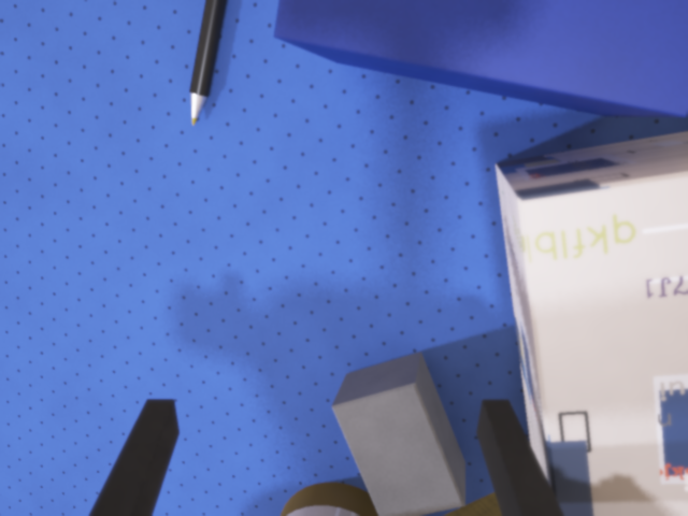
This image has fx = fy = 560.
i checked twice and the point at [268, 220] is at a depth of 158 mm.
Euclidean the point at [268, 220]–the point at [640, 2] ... 103 mm.
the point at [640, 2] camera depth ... 83 mm.
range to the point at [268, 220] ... 158 mm.
